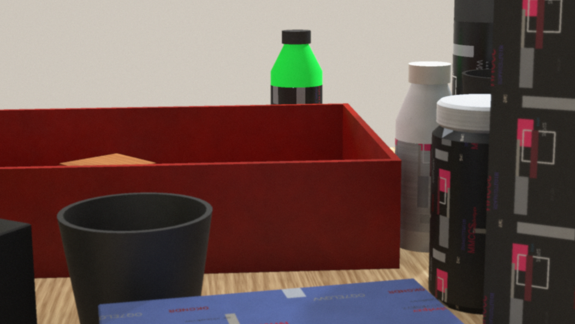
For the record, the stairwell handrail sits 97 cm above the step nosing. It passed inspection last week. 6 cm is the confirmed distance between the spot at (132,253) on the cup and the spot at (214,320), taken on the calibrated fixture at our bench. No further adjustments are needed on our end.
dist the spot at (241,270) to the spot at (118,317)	22 cm
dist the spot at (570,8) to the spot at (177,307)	23 cm
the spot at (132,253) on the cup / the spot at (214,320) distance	6 cm
